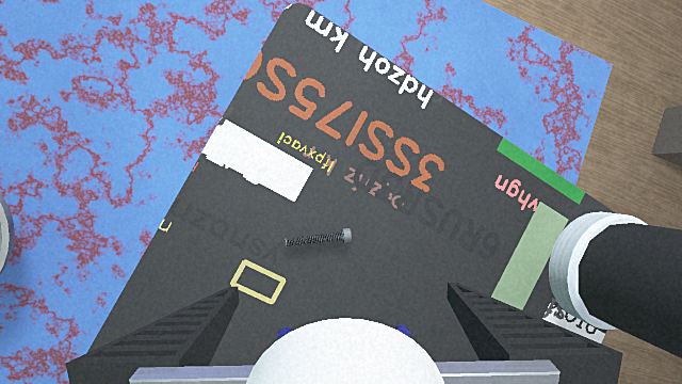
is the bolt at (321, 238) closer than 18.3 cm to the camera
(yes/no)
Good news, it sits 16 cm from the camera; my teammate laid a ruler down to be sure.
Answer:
yes
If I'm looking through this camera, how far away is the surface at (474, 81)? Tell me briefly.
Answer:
It's 17.7 cm away.
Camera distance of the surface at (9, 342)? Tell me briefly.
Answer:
Depth: 14.2 cm.
